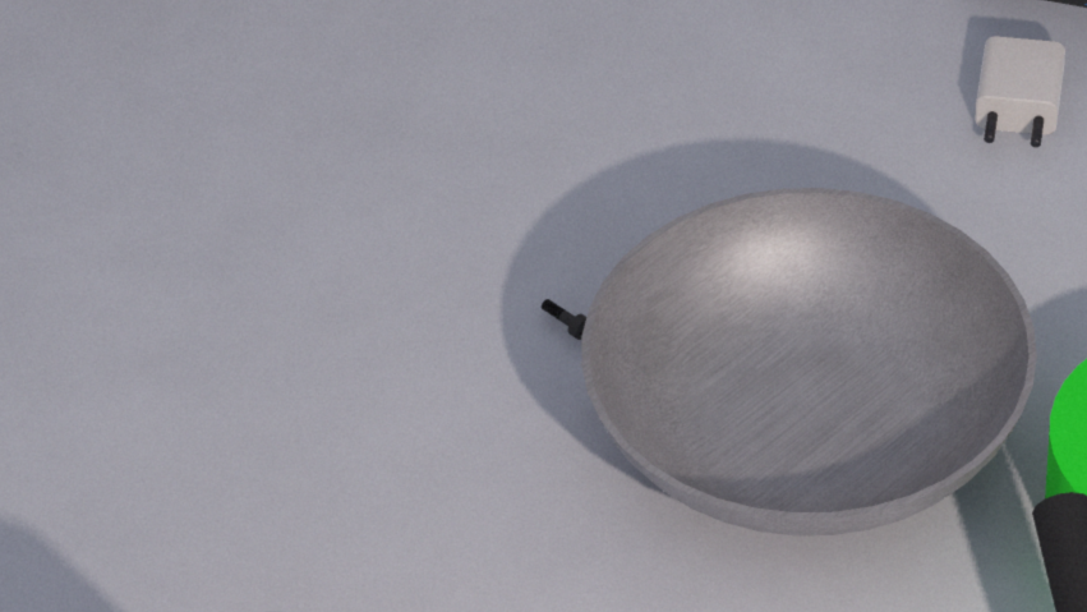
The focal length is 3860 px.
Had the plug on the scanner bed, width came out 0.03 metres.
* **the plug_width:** 0.03 metres
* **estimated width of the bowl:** 0.16 metres
